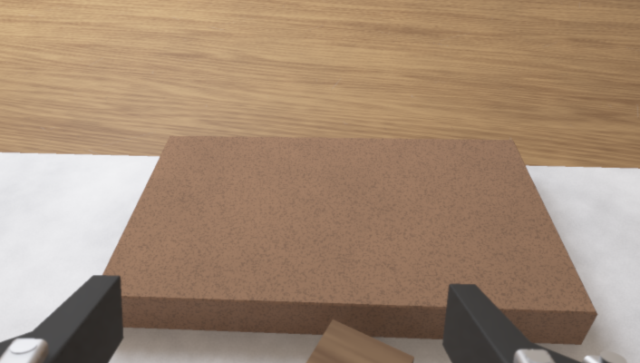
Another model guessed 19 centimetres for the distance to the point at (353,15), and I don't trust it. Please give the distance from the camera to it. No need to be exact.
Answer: 61 centimetres
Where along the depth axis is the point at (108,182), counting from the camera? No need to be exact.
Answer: 36 centimetres
